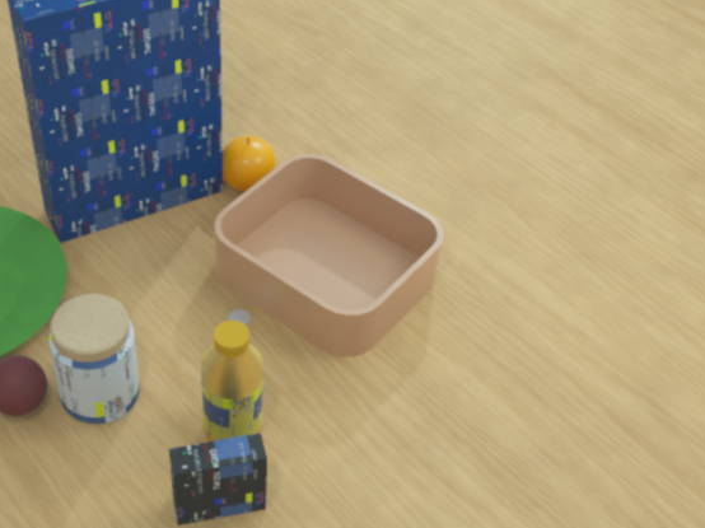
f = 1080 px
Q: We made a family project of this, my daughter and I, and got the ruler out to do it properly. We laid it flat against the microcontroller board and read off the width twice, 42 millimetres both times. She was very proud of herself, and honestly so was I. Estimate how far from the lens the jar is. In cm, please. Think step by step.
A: Physical span ~ 7.1 cm
Edges: (54, 363), (135, 354)
Span in the image = sqrt((135 - 54)**2 + (363 - 354)**2) = 81 px
Depth = focal length * physical span / span in the image = 1080 * 7.1 / 81 = 94.7 cm
